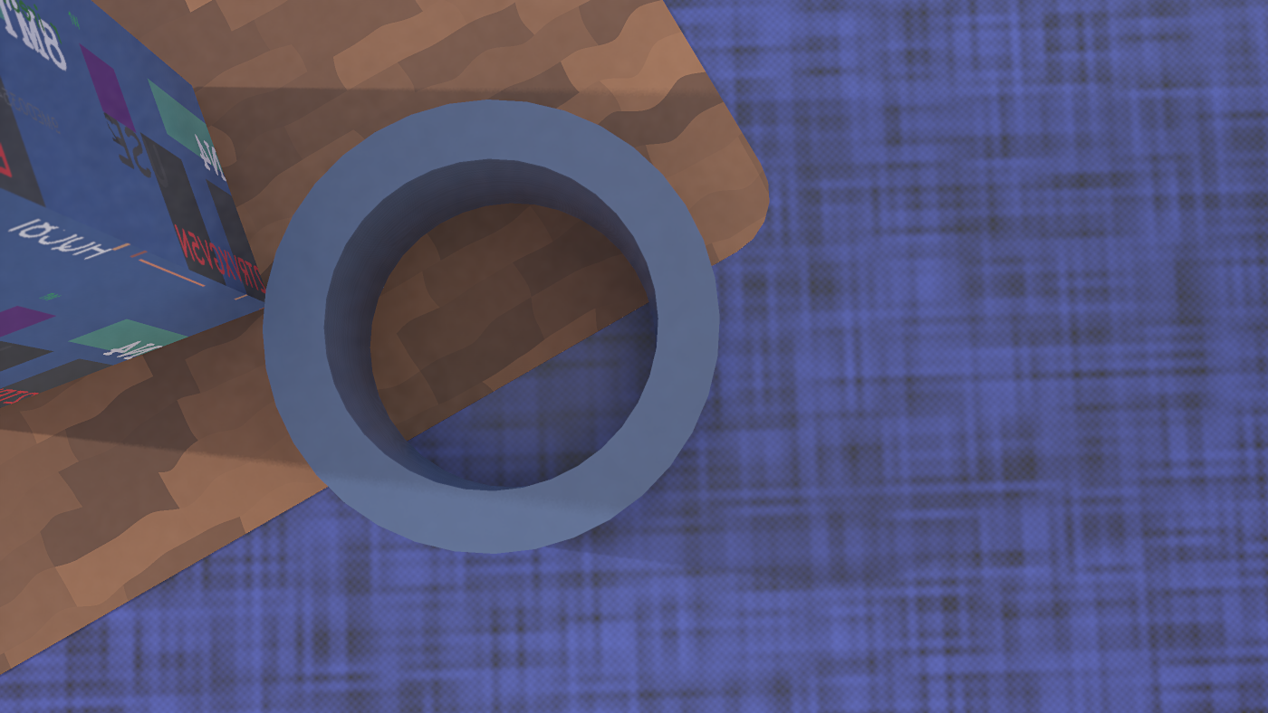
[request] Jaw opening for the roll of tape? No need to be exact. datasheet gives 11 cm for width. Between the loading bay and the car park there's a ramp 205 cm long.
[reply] 11 cm wide.
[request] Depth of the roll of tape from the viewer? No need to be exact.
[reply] The camera is 32 cm from the roll of tape.
